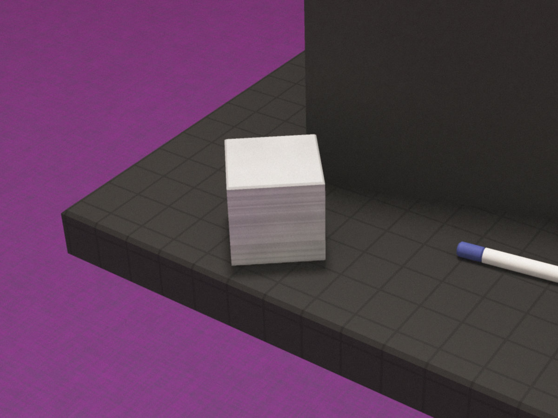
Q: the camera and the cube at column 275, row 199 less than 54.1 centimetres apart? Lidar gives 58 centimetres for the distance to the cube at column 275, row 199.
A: No
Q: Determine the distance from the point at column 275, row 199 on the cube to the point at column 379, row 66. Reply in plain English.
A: The vector from the point at column 275, row 199 on the cube to the point at column 379, row 66 has a length of 10.3 centimetres.
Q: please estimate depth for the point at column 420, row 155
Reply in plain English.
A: The distance between the lens and the point at column 420, row 155 is 64 centimetres.
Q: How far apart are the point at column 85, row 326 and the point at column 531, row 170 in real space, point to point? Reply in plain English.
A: The point at column 85, row 326 and the point at column 531, row 170 are 136.3 centimetres apart.
